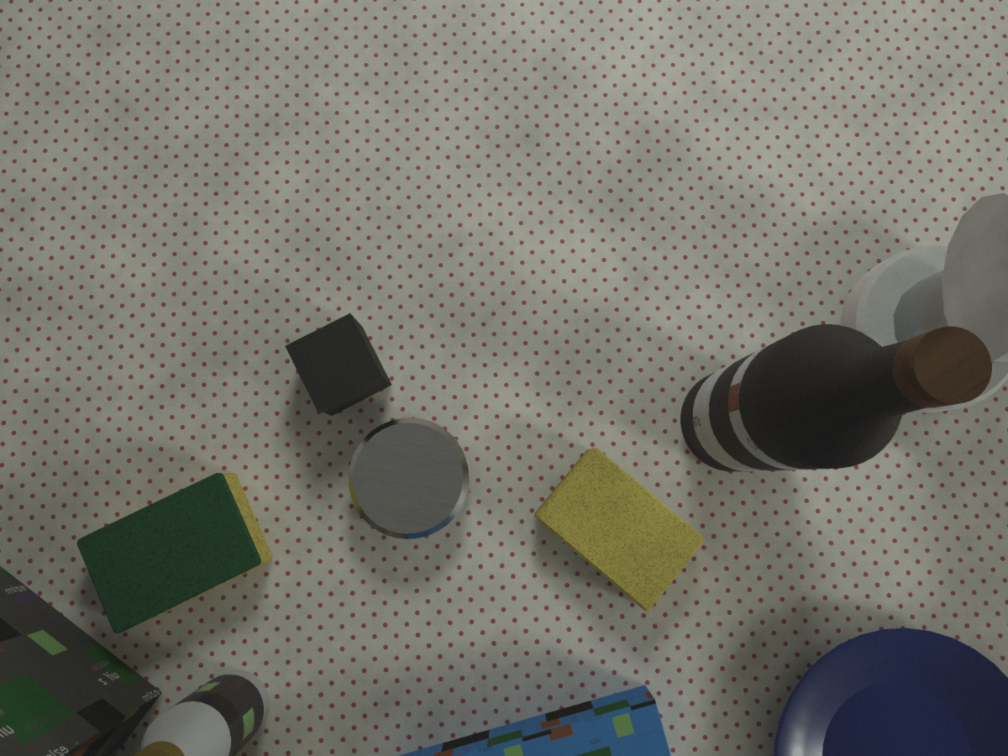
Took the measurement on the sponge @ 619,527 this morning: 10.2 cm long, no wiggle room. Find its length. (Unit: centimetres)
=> 10.2 cm
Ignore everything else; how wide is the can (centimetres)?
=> 8.4 cm
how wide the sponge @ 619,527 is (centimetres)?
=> 6.5 cm
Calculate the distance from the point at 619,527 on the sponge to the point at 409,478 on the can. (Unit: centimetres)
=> 15 cm
